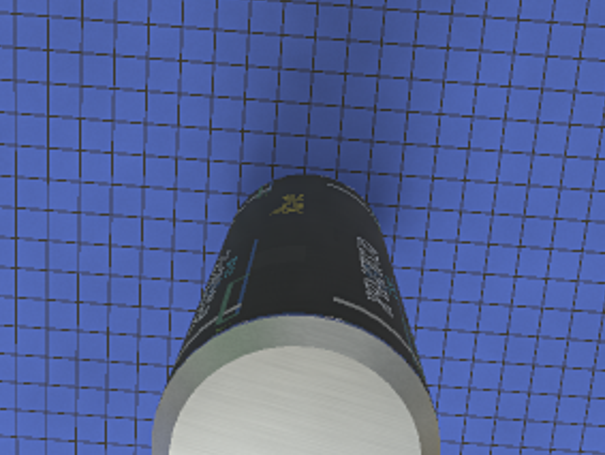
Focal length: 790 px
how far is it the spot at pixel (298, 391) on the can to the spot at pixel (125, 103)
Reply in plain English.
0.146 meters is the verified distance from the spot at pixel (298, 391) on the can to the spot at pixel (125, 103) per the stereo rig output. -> Taking depth into account, the spot at pixel (298, 391) on the can and the spot at pixel (125, 103) are 0.146 meters apart.
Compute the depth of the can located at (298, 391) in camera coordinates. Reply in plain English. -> In camera coordinates, the can located at (298, 391) has a depth of 0.135 meters.
